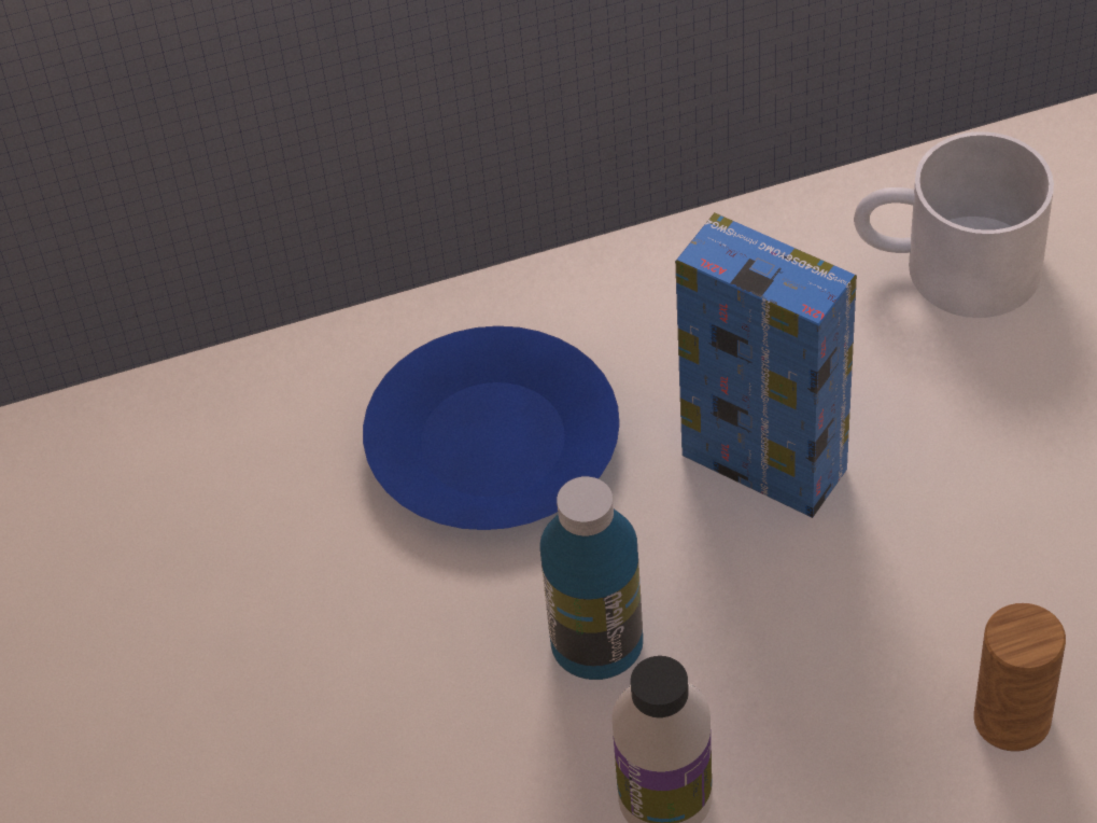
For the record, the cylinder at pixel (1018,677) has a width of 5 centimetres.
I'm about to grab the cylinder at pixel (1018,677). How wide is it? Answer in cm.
5 centimetres
